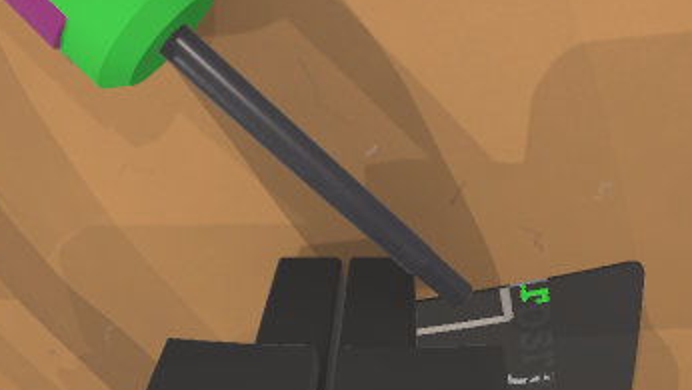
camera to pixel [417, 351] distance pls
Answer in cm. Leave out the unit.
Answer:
6.1
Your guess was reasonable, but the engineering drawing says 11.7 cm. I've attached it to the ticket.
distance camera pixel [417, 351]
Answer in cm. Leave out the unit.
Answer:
11.7
